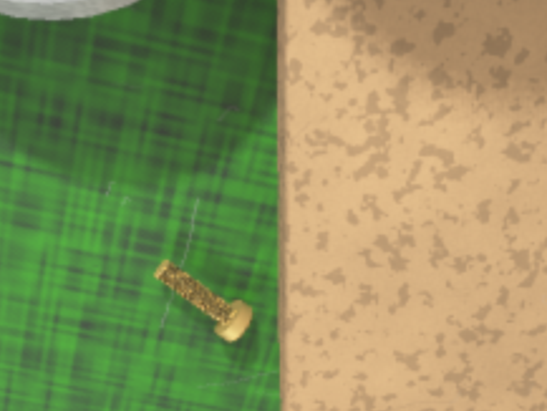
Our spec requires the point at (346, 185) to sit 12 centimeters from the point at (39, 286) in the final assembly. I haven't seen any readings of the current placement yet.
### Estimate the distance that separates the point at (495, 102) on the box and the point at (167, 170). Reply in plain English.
It comes to 8.7 centimeters.

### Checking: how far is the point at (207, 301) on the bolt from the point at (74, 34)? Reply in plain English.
Close to 7.7 centimeters.

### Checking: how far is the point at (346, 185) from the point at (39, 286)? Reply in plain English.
I'd say 10.3 centimeters.

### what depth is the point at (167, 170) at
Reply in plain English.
The point at (167, 170) sits about 20.9 centimeters away.

